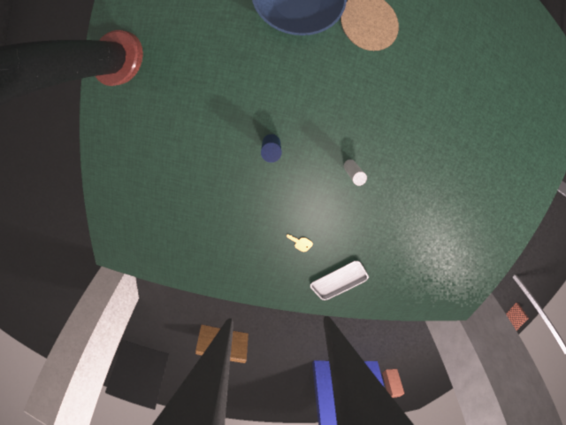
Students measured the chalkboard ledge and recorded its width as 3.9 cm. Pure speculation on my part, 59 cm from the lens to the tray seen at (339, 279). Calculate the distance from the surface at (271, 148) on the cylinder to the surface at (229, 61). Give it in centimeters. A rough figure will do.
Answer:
14 cm
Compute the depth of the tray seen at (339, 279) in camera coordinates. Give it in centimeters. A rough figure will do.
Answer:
53 cm
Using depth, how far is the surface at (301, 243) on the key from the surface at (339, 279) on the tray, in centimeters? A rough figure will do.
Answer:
14 cm
